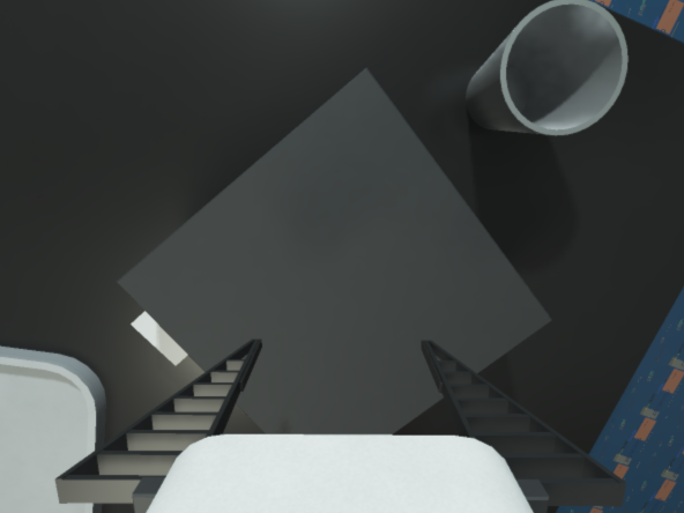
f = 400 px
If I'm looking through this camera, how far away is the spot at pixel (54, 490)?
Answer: about 35.7cm
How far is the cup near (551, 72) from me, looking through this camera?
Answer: about 26.1cm
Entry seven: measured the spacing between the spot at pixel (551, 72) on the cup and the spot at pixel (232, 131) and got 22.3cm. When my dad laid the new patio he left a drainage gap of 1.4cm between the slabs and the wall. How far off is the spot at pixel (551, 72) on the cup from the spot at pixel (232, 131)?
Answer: 22.3cm
